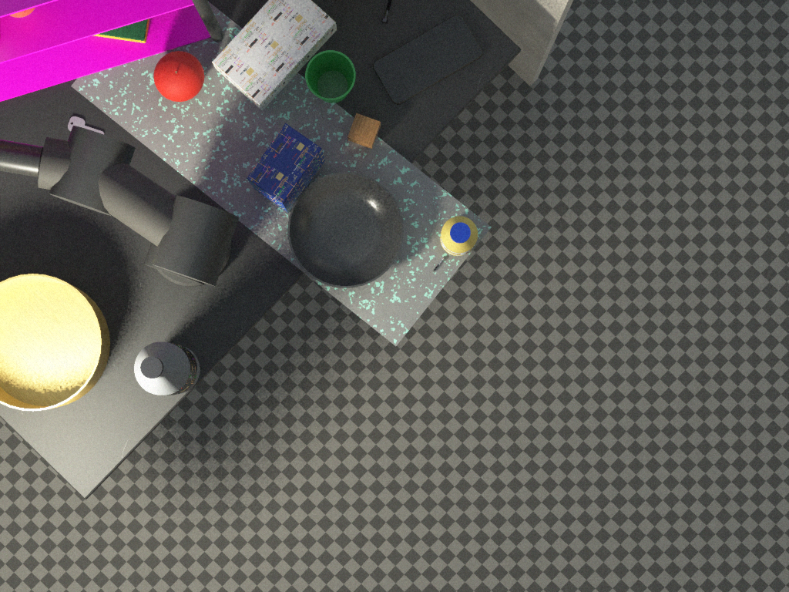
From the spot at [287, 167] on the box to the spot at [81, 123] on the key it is 0.37 m.
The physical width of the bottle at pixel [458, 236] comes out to 0.05 m.
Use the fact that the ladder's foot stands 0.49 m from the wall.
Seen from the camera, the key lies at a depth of 3.13 m.
